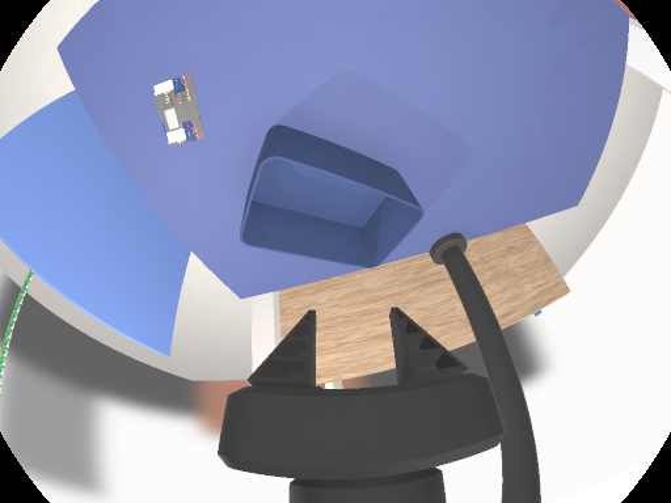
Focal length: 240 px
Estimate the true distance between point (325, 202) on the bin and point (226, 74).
22.8 centimetres

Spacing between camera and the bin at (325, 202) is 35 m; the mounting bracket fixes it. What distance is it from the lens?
About 35.2 centimetres, going by the photo. Is 35 m a typo?

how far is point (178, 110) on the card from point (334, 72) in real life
18.8 centimetres

